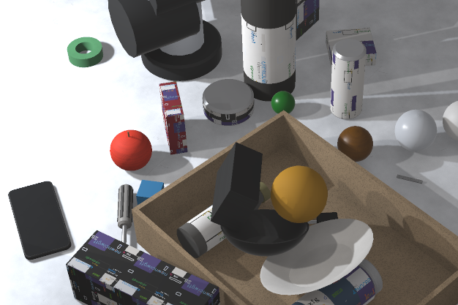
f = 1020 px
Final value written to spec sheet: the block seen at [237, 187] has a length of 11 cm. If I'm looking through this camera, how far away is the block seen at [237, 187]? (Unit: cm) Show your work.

Real span ≈ 11.0 cm (from the question)
Edge pixels: (232, 230), (243, 145)
Span in the image = sqrt((243 - 232)^2 + (230 - 145)^2) = 86 px
Depth = focal length * real span / span in the image = 1020 * 11.0 / 86 = 130.5 cm
